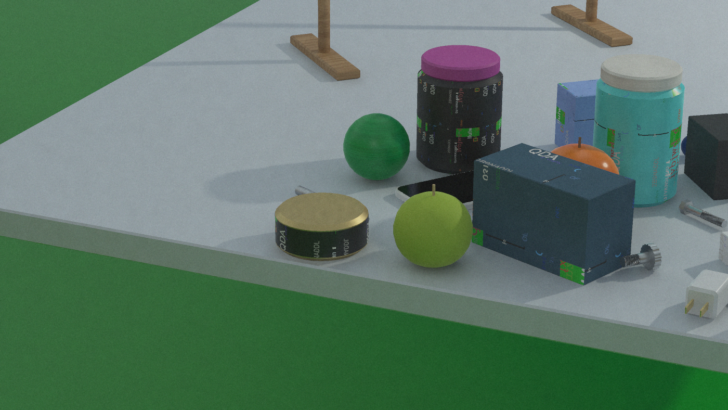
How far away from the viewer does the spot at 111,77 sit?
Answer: I'd say 395 cm.
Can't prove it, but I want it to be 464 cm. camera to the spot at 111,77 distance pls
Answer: 395 cm from the camera.
